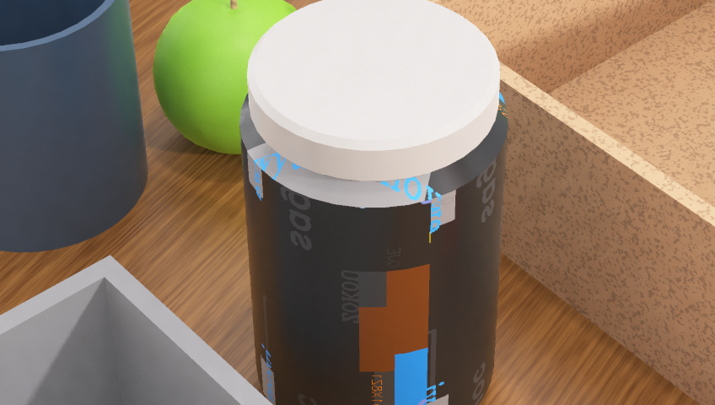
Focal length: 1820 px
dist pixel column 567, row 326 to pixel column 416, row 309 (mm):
102
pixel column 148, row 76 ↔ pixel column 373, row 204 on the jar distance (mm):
242
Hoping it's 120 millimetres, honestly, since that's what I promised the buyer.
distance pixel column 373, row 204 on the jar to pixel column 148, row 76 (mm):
242
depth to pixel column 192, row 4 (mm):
667
